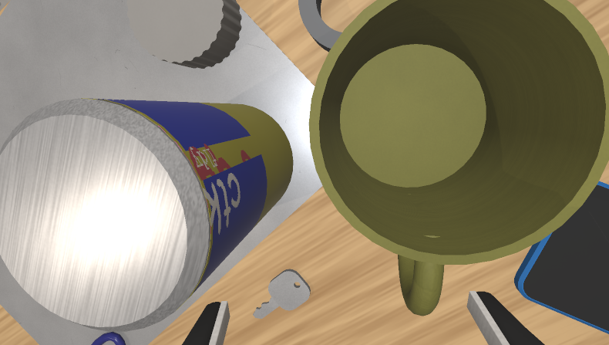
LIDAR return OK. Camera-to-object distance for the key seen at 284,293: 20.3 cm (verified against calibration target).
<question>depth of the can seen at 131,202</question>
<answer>8.3 cm.</answer>
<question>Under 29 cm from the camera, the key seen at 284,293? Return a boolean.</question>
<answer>True</answer>
